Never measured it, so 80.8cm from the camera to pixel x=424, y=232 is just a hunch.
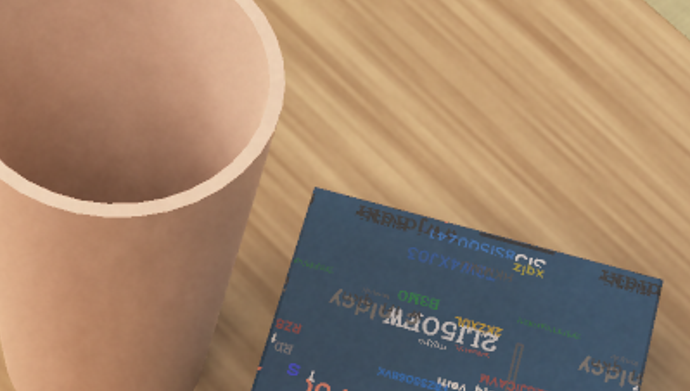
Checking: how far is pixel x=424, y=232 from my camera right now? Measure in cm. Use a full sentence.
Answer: Pixel x=424, y=232 is at a depth of 58.5cm.
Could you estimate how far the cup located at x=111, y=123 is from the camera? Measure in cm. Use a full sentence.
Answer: The camera depth at the cup located at x=111, y=123 is 55.8cm.
